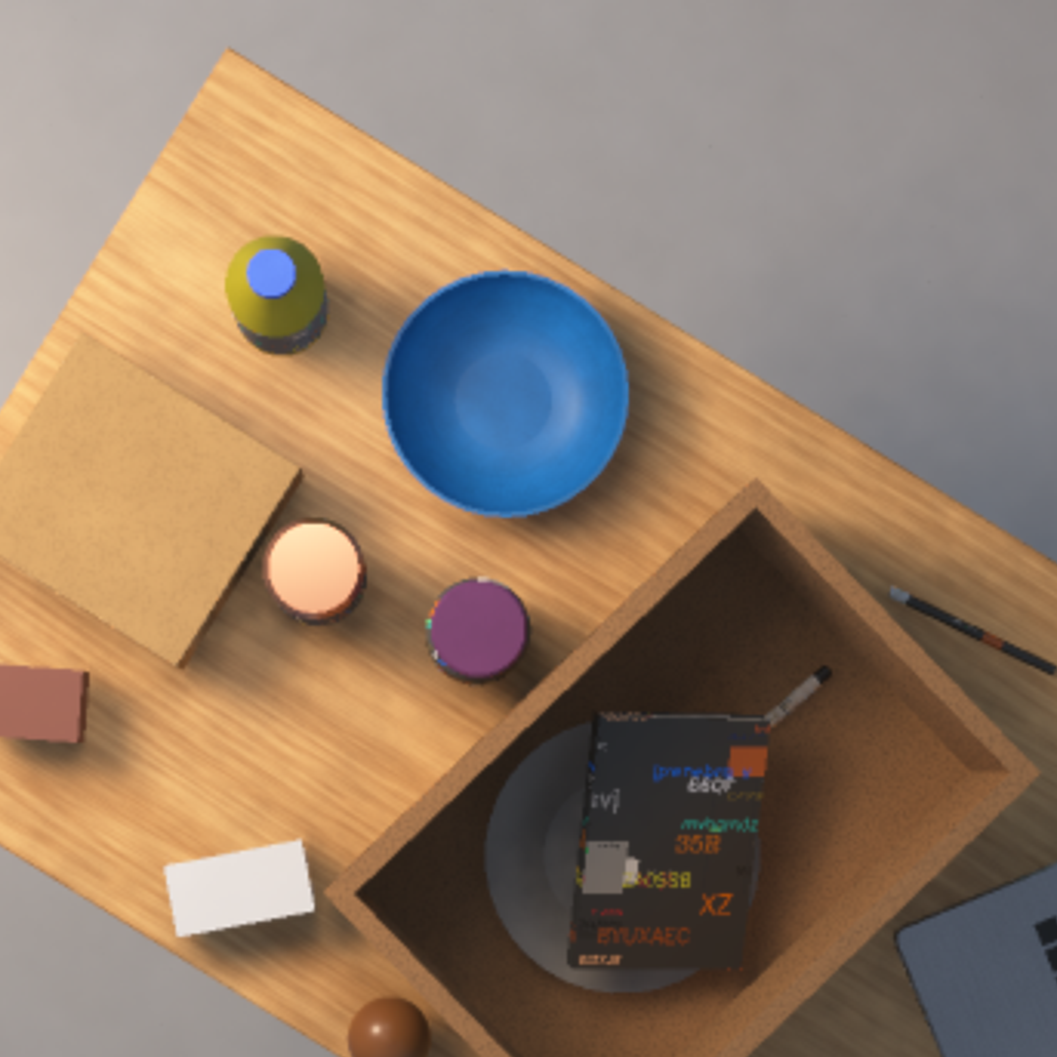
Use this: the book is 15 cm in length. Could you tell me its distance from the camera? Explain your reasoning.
Physical size ≈ 15.0 cm (as stated)
Endpoints: (655, 965), (682, 714)
Size in pixels = √((682 − 655)² + (965 − 714)²) = 252 px
Focal length ≈ 3670 px
Depth = focal length × physical size ÷ size in pixels = 3670 × 15.0 ÷ 252 = 218.5 cm
